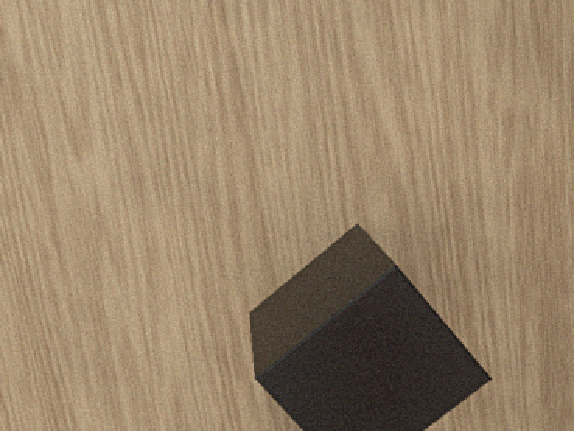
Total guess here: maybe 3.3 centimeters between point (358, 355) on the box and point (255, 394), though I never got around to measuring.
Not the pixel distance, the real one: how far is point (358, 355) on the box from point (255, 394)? About 9.2 centimeters.
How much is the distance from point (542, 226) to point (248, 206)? About 12.5 centimeters.
